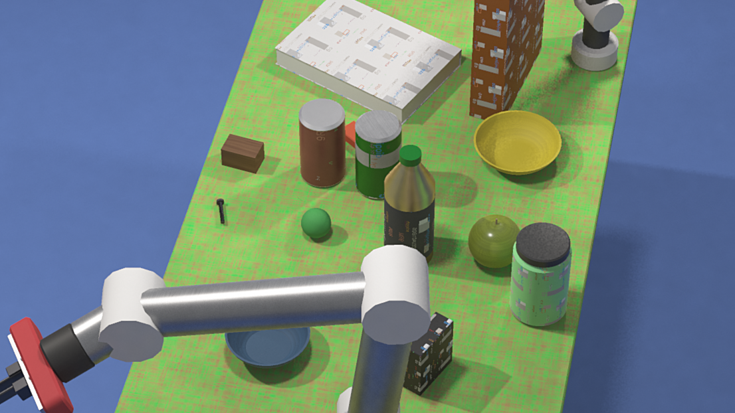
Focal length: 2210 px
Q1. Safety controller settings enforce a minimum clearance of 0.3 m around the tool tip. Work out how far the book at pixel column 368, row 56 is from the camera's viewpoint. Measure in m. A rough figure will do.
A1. 3.3 m

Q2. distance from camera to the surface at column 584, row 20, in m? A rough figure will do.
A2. 3.3 m

